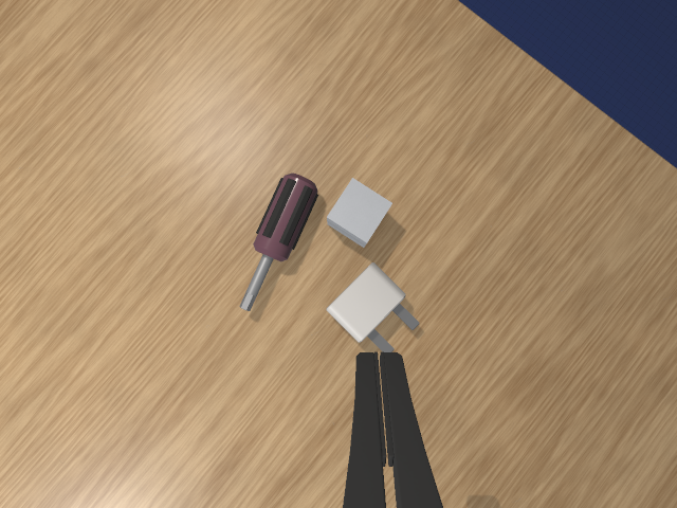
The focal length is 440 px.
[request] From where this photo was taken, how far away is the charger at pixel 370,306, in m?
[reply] 0.26 metres
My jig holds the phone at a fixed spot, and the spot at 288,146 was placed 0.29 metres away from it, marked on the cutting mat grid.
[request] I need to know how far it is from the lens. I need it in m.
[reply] 0.29 metres
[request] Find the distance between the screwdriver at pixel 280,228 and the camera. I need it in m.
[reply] 0.261 metres
